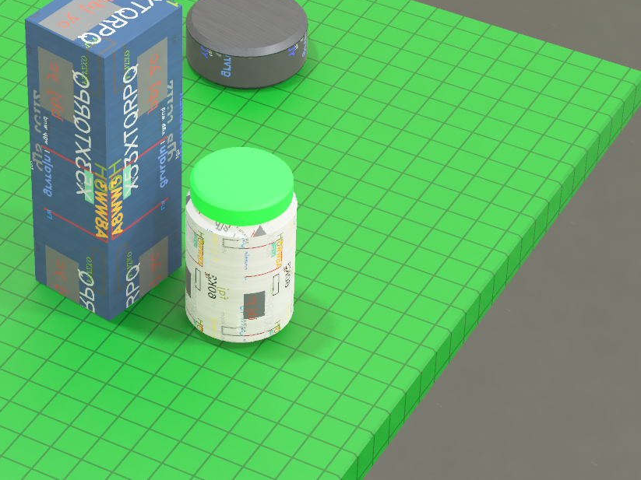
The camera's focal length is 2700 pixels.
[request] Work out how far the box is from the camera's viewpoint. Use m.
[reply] That's 1.59 m.
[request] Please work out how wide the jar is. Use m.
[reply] I'd say 0.07 m.
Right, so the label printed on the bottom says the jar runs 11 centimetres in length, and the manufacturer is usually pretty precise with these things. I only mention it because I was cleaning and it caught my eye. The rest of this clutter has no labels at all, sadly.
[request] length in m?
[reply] 0.11 m.
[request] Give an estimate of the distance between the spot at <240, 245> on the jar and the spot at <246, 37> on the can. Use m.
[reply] 0.26 m
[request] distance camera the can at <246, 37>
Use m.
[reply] The camera is 1.7 m from the can at <246, 37>.
